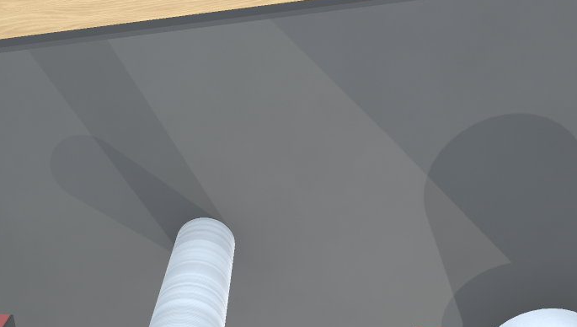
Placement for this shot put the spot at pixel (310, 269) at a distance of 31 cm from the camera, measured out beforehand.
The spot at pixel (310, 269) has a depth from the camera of 31 cm.
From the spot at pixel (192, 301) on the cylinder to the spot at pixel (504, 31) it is 19 cm.
